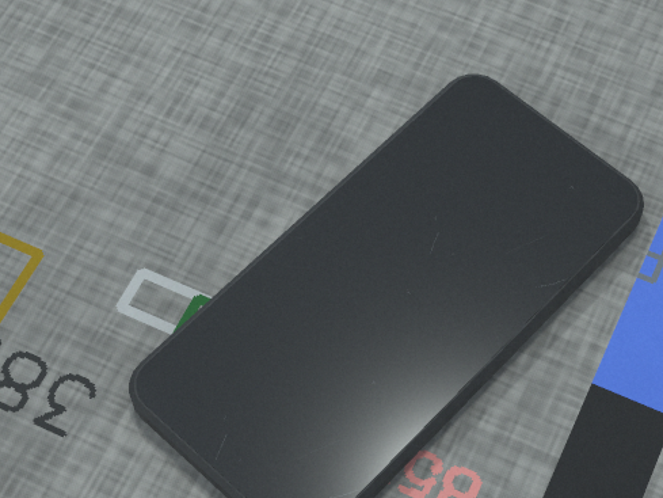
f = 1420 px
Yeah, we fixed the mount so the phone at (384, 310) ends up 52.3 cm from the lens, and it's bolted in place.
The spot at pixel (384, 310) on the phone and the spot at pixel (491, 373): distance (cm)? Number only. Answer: 4.6
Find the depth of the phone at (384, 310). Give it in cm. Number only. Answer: 52.3
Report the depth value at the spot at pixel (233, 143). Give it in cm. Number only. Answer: 57.3
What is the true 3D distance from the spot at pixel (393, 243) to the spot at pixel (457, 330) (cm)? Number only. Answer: 4.3
